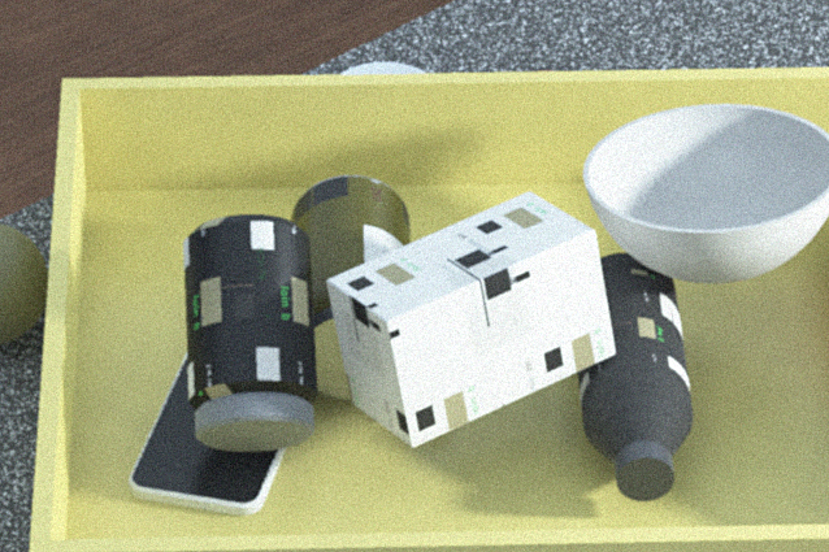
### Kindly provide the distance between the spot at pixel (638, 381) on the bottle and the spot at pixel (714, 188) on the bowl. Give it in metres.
About 0.17 m.

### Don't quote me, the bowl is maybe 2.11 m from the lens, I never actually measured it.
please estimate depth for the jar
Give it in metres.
I'd say 1.95 m.

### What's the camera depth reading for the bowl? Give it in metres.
Maybe 2.1 m.

